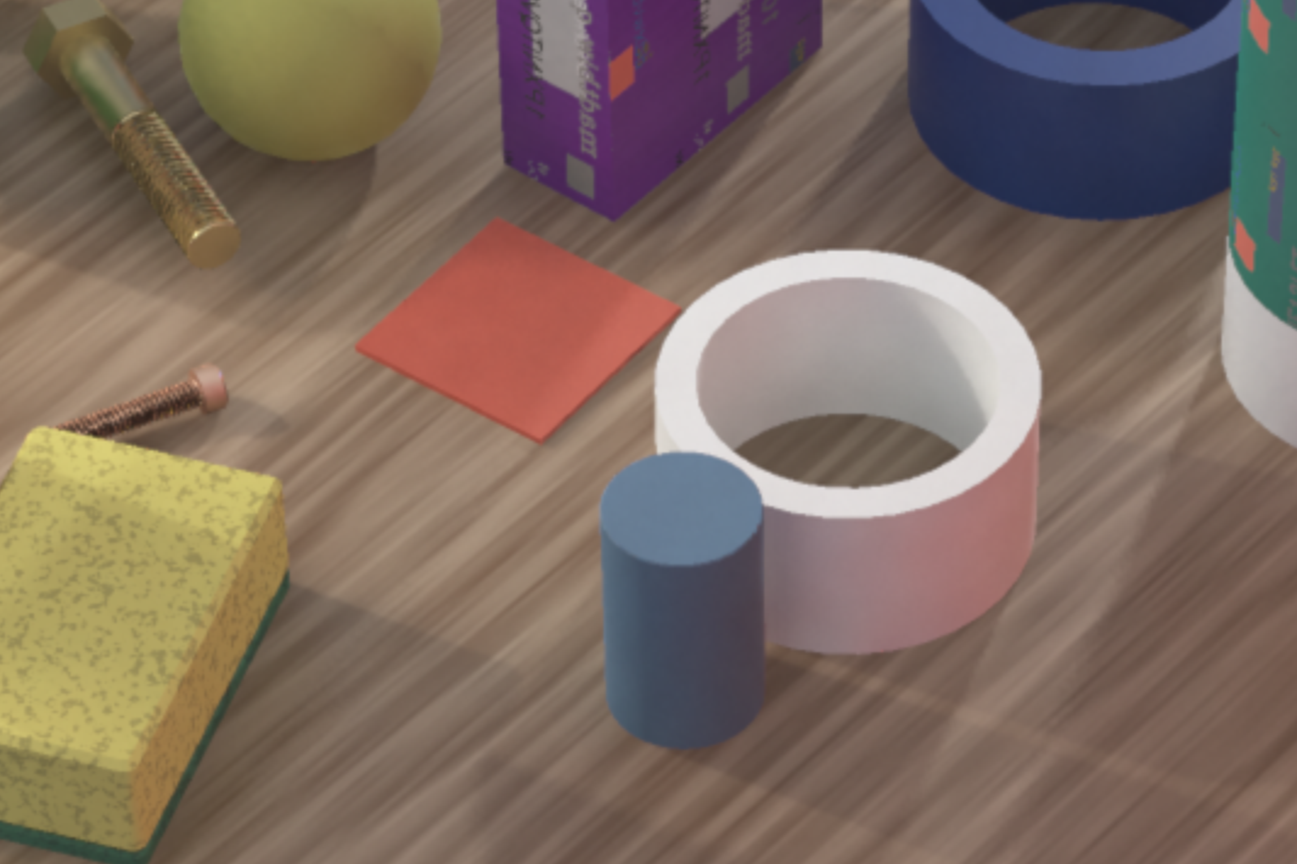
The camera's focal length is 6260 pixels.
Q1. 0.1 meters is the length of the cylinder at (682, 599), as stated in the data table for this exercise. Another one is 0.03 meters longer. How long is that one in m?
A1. 0.13 meters

